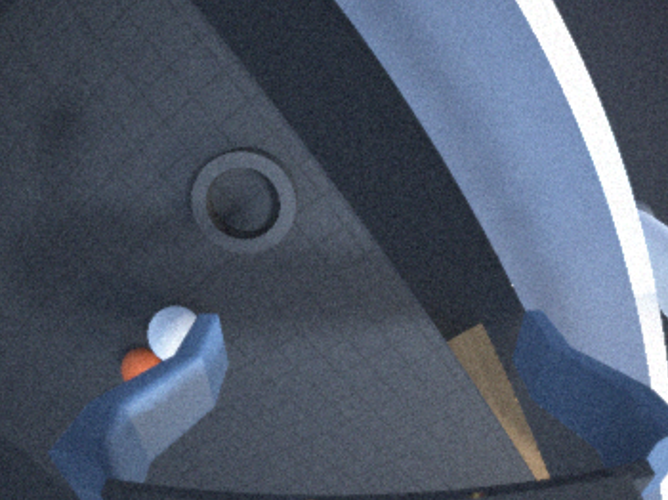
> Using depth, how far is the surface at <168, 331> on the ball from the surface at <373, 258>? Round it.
About 24 cm.
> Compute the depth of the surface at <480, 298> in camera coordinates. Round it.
About 147 cm.
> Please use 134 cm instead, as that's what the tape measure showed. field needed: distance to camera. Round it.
134 cm.
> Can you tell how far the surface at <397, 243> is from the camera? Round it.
About 126 cm.
